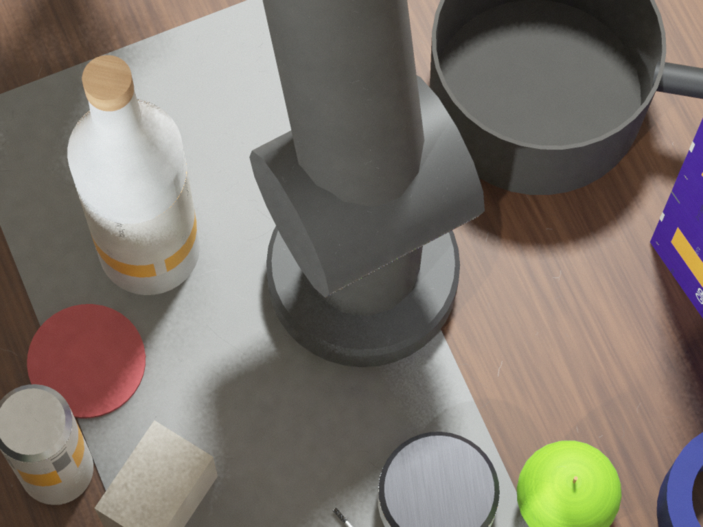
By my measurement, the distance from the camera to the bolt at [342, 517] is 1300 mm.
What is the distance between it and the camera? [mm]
I'll go with the given 1300 mm.
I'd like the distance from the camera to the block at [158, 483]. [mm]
The camera is 1259 mm from the block at [158, 483].
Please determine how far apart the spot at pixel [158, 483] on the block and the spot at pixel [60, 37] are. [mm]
343 mm
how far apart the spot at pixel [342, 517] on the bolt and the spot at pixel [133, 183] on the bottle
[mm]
266 mm
